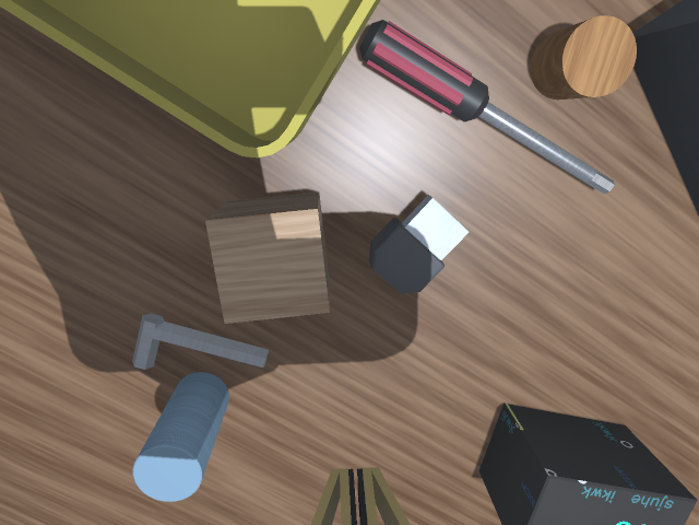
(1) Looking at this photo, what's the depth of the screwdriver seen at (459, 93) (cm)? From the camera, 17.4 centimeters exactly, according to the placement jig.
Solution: 17.4 centimeters
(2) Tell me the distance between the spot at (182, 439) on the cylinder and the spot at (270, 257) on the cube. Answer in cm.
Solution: 7.5 centimeters
